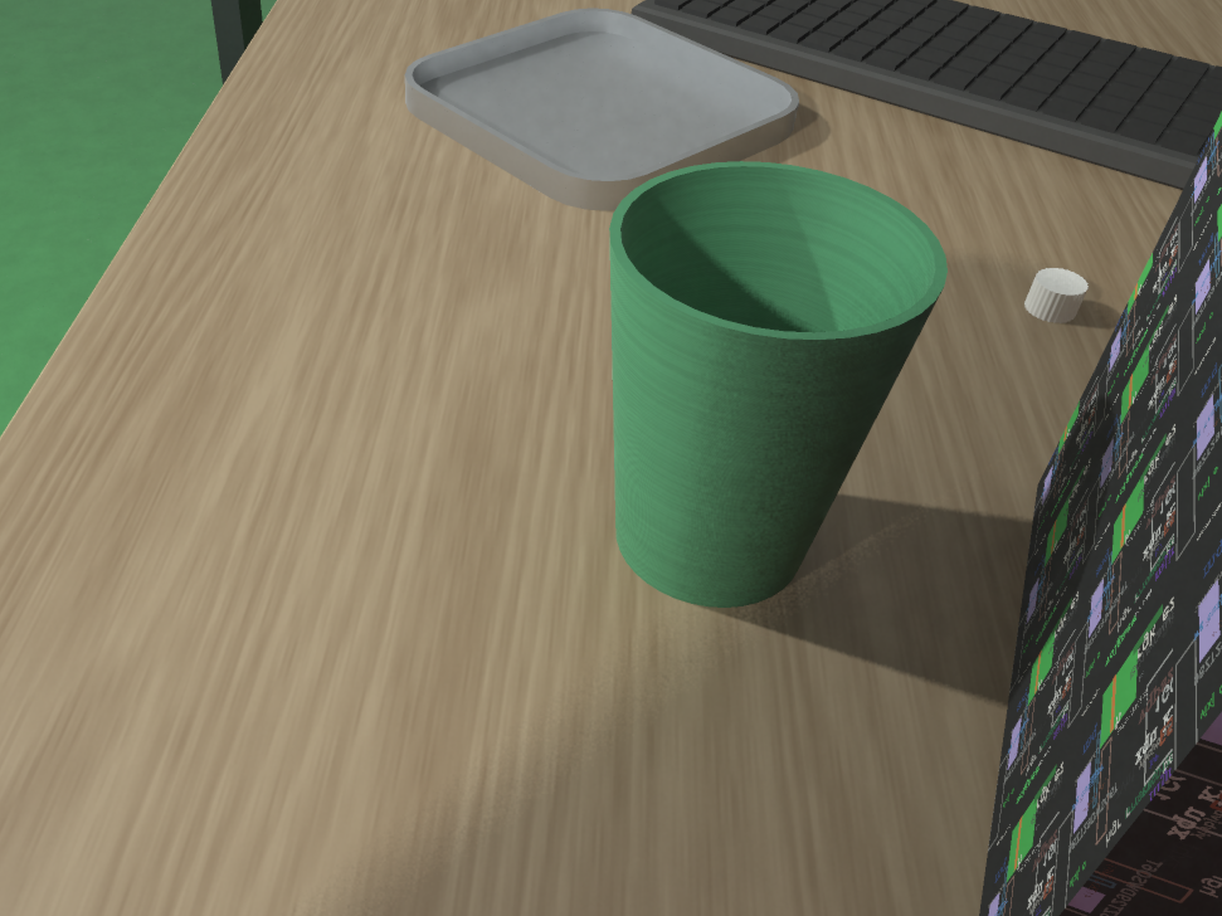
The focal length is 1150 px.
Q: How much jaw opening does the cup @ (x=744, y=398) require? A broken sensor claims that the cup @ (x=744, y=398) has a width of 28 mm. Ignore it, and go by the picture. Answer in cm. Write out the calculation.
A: Distance from the camera ≈ 31.0 cm
Edges: (611, 310), (864, 440)
Apparent span = sqrt((864 - 611)^2 + (440 - 310)^2) = 284 px
Real span = distance from the camera * apparent span / focal length = 31.0 * 284 / 1150 = 7.7 cm
